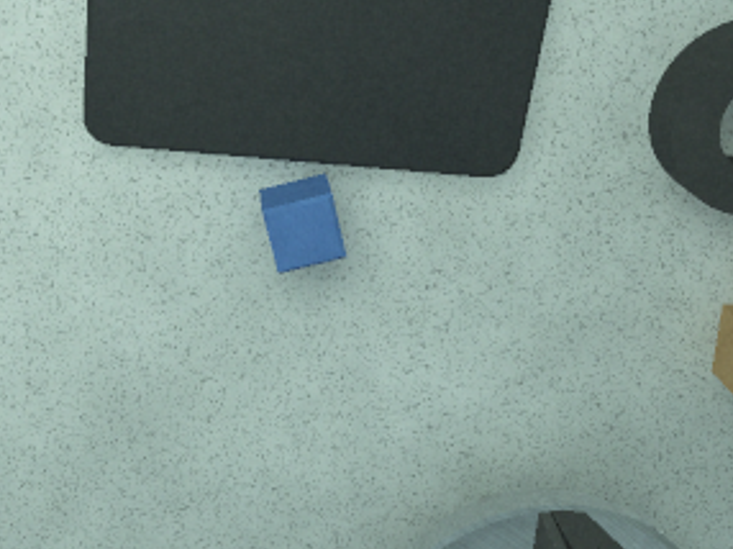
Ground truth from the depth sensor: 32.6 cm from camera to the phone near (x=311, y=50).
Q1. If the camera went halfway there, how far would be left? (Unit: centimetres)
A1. 16.3 cm

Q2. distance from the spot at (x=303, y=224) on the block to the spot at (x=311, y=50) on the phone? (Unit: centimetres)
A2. approximately 5.6 cm

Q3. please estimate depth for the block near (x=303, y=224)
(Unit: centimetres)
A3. approximately 33.3 cm

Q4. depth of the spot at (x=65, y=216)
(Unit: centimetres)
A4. approximately 34.5 cm

